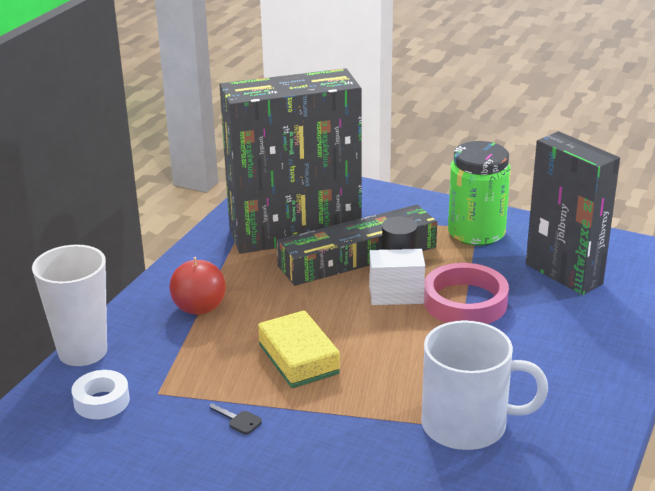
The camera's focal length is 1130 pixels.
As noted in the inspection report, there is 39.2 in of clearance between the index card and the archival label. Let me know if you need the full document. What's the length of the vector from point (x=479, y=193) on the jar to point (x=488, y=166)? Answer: 1.4 in.
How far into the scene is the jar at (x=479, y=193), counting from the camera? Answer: 54.1 in.
